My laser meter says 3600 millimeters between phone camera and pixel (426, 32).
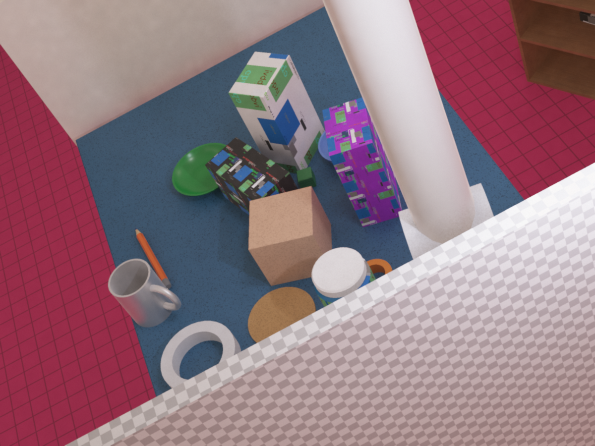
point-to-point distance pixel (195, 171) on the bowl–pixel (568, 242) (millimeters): 1158
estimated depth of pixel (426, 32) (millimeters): 3600
